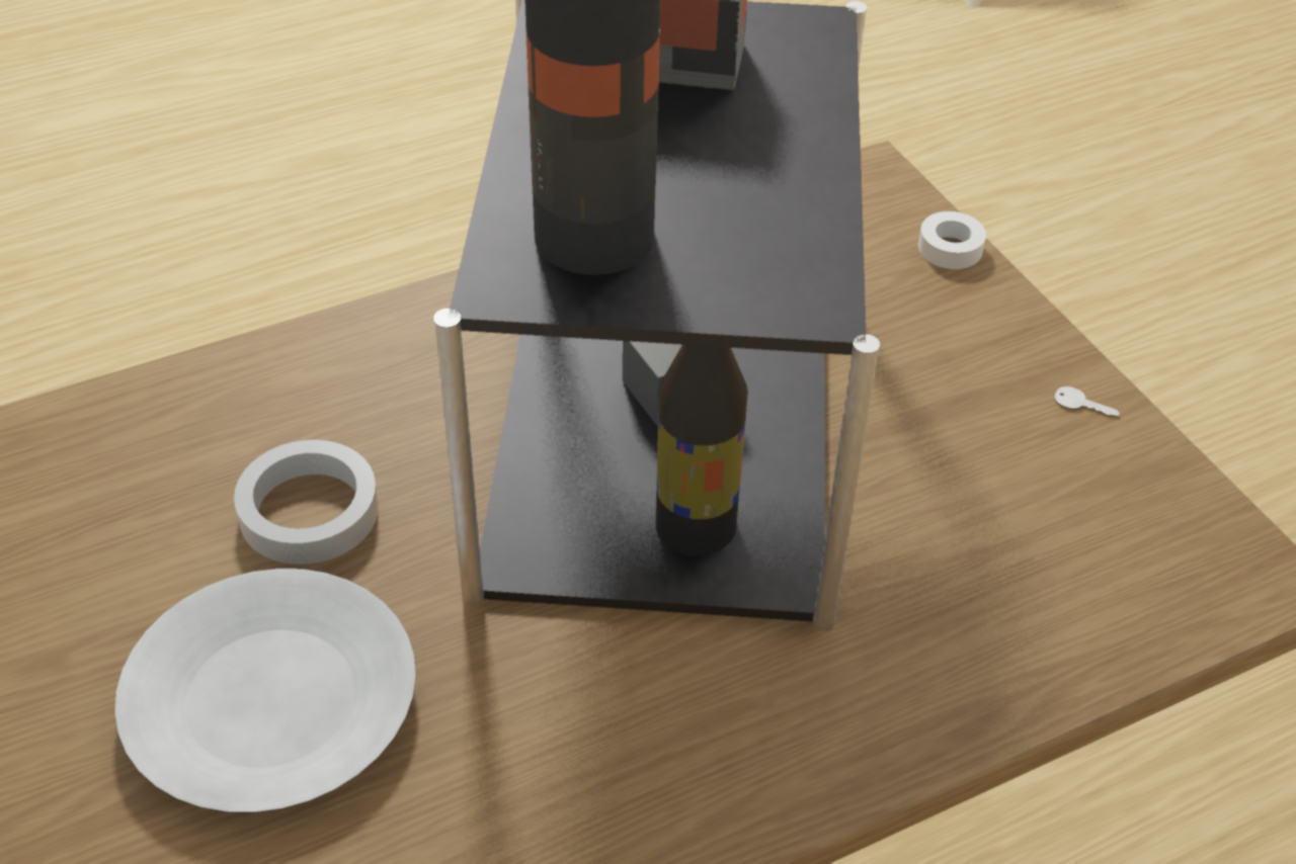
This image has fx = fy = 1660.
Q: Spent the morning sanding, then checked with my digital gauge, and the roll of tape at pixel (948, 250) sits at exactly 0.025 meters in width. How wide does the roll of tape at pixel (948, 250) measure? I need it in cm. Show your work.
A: True span ≈ 2.5 cm (as stated)
There's nothing to calculate: the width is 2.5 cm.
